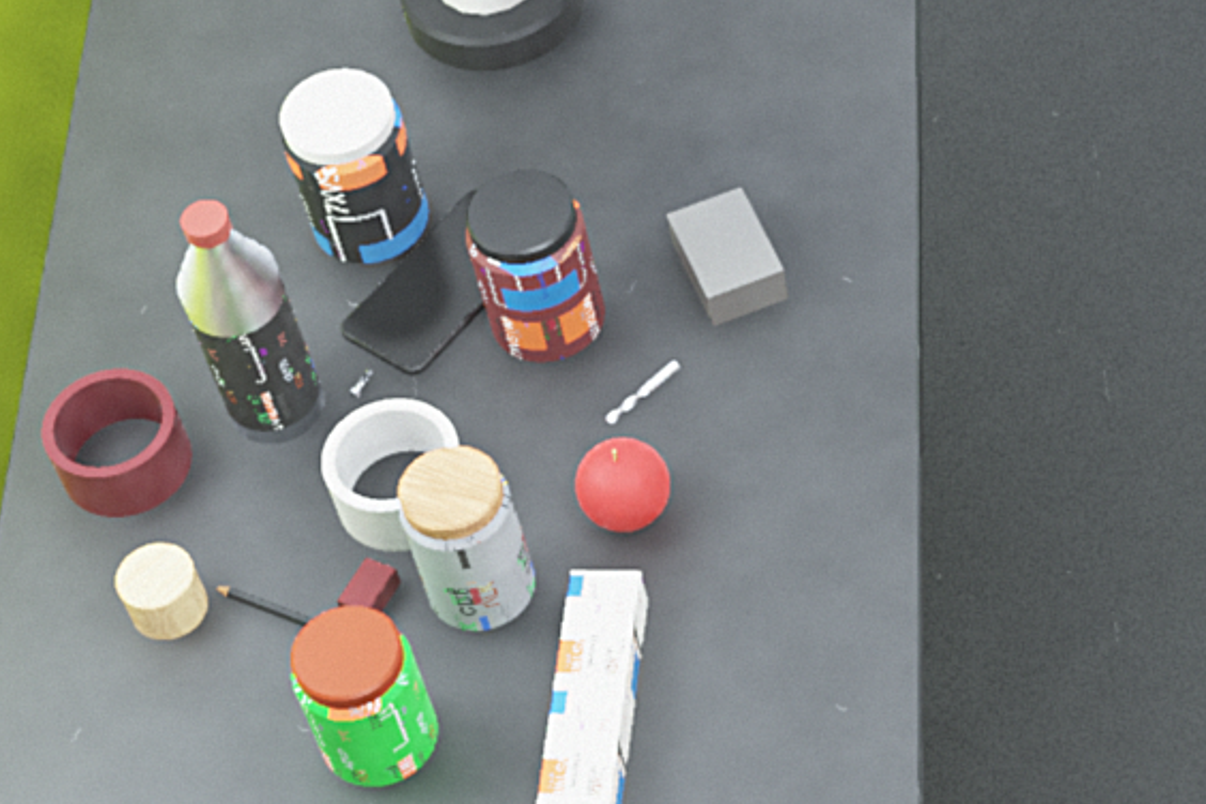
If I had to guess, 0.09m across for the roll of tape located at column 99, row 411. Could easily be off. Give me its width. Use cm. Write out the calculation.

Distance from the camera ~ 227.3 cm
Endpoints: (59, 472), (176, 413)
Size in the image = sqrt((176 - 59)**2 + (472 - 413)**2) = 131 px
Focal length ~ 3360 px
Actual size = distance from the camera * size in the image / focal length = 227.3 * 131 / 3360 = 8.9 cm
